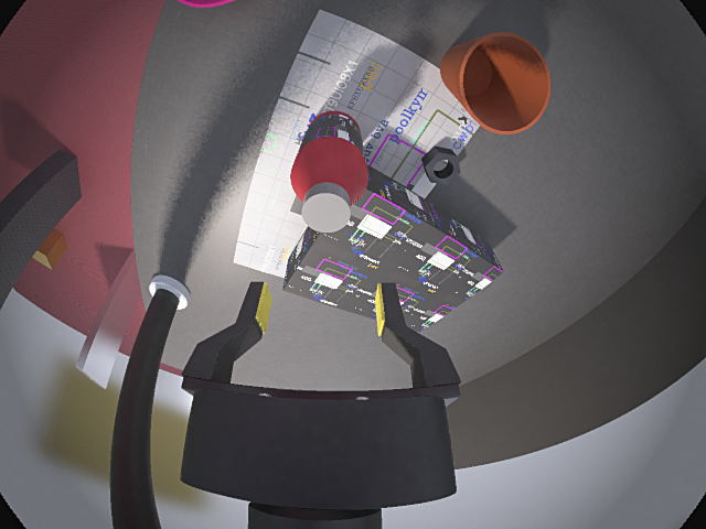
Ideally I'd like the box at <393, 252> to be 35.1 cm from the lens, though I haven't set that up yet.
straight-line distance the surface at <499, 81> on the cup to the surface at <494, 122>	6.9 cm
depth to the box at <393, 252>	30.2 cm
